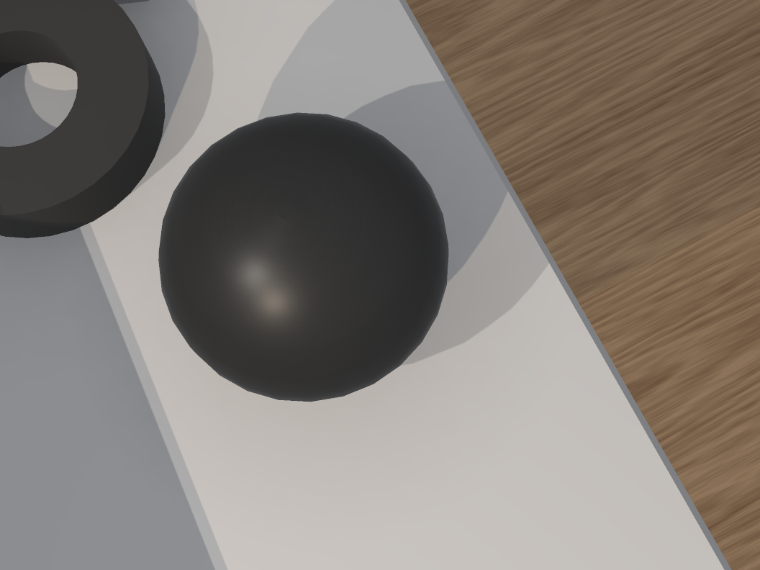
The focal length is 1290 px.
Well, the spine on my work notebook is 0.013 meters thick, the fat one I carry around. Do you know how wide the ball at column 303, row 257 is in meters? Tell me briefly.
I'd say 0.064 meters.
